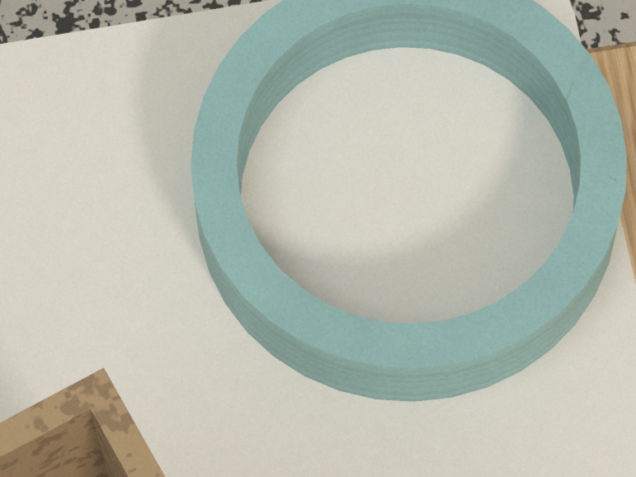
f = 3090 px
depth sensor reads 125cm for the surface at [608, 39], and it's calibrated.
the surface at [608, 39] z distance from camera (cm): 125
